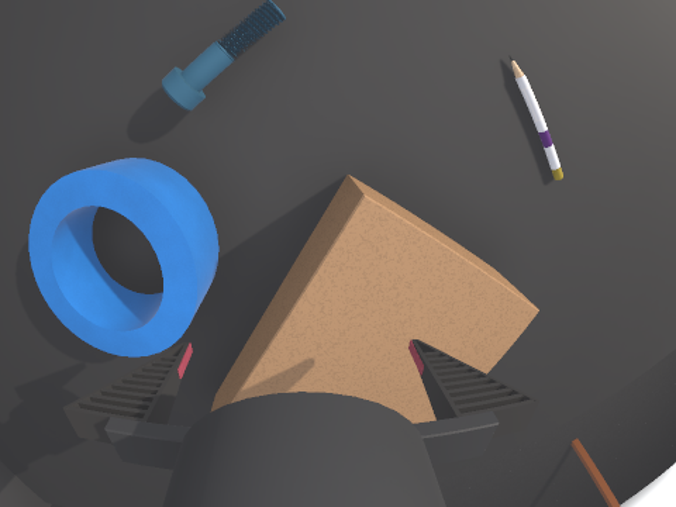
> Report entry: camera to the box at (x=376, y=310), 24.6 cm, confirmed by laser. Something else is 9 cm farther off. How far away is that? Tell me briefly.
Going by the figure you gave, it's 33.6 cm.
